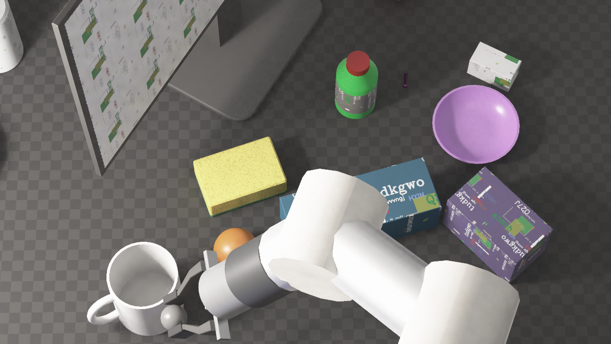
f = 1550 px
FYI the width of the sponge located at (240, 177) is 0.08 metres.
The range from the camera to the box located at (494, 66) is 2.15 metres.
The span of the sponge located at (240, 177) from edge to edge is 0.08 metres.
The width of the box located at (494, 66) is 0.07 metres.
